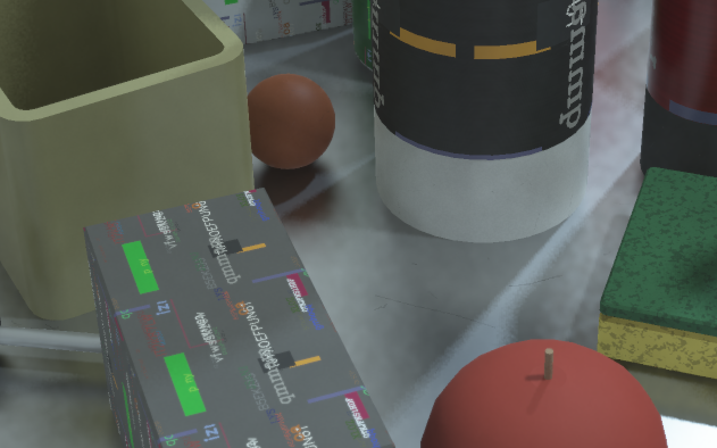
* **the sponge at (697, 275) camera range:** 61.3 cm
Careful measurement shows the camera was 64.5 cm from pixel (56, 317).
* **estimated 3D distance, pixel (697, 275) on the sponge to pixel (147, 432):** 21.9 cm
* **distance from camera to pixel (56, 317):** 64.5 cm
